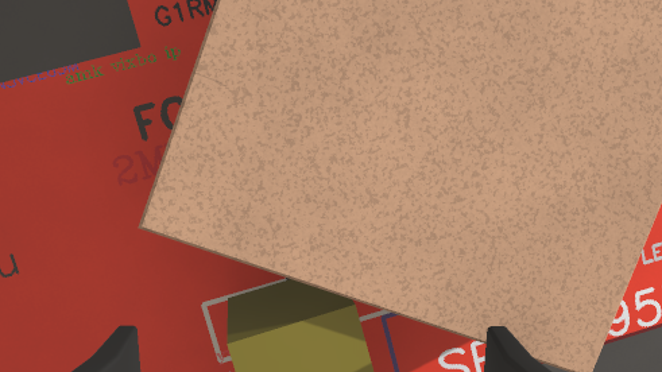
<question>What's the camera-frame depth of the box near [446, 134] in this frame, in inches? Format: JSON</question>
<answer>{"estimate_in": 6}</answer>
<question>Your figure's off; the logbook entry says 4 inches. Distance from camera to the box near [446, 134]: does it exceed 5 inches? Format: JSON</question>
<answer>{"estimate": false}</answer>
